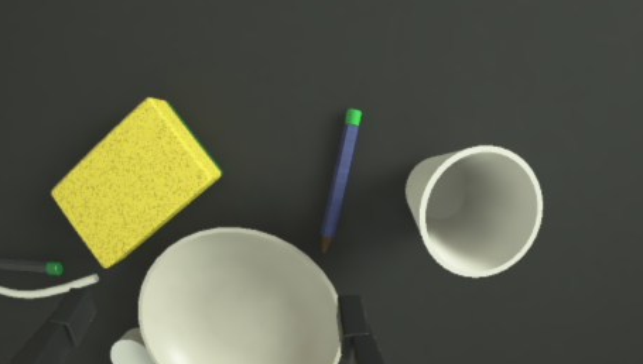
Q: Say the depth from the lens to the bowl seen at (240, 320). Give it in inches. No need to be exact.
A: 13 inches
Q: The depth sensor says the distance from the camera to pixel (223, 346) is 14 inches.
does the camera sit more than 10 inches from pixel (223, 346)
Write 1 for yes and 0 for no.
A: 1
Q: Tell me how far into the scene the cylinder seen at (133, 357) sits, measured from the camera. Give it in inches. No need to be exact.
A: 13 inches
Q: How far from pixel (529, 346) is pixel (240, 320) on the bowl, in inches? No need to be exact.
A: 10 inches
